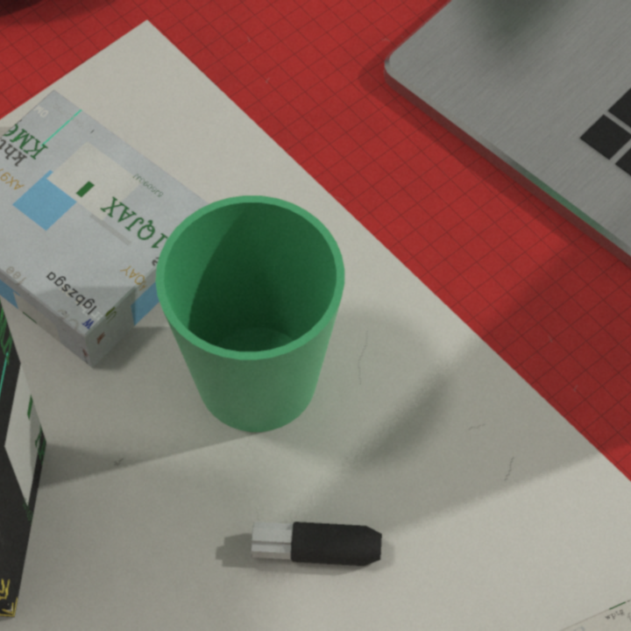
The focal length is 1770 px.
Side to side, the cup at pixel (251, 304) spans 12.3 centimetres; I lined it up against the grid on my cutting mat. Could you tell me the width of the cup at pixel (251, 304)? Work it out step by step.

True size: about 12.3 cm, as given
Answer: 12.3 cm
